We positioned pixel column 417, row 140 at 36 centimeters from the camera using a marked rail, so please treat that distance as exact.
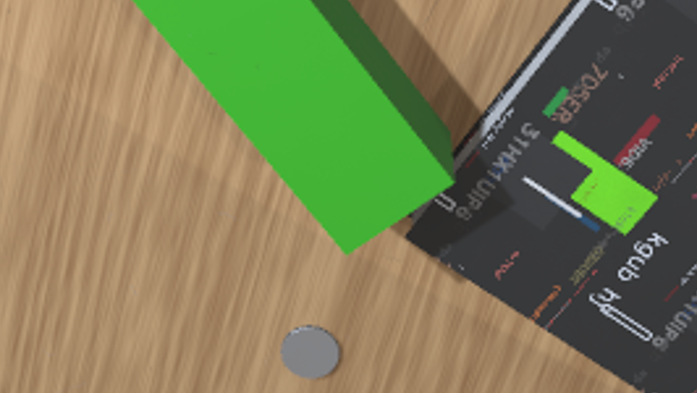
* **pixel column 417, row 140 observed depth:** 36 centimeters.
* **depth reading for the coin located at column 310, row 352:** 44 centimeters.
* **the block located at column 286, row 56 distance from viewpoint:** 35.2 centimeters.
